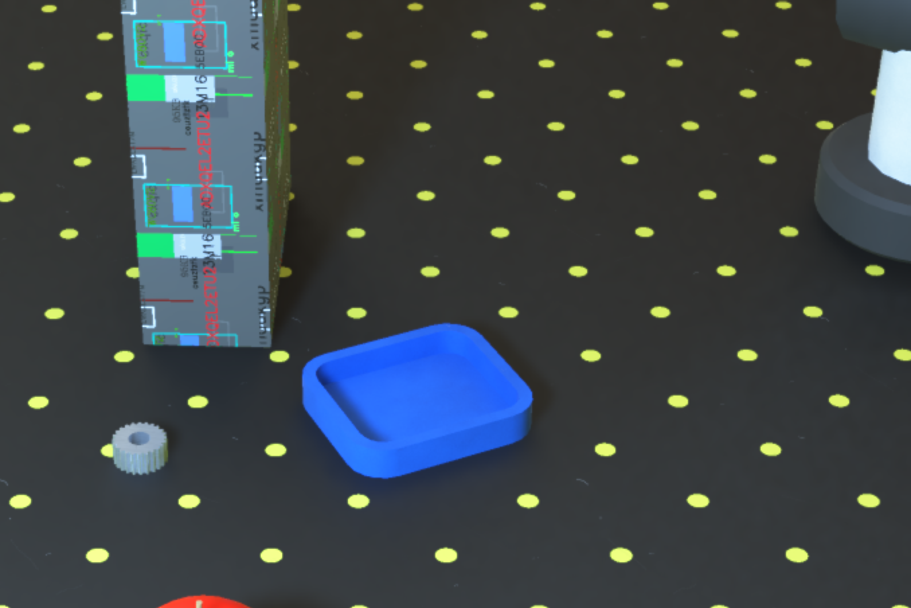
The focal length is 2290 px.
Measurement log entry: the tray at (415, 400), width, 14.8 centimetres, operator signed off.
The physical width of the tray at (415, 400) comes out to 14.8 centimetres.
